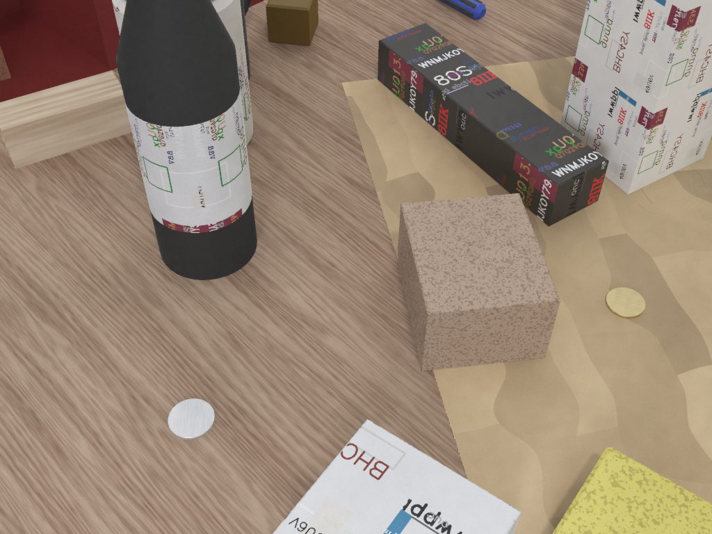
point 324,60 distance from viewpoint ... 679 mm
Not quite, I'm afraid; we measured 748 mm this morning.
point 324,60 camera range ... 748 mm
